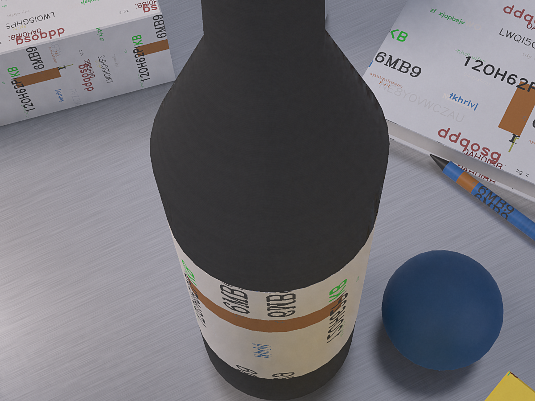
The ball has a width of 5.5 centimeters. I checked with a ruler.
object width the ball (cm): 5.5
